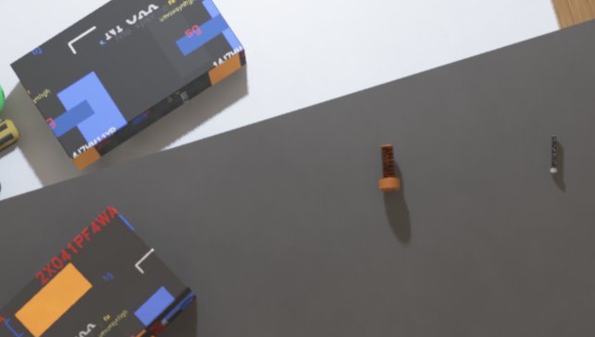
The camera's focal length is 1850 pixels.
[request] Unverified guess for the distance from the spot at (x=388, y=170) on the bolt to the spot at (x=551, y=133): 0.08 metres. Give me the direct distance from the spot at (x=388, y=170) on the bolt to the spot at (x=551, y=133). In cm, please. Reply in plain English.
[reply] approx 10.4 cm
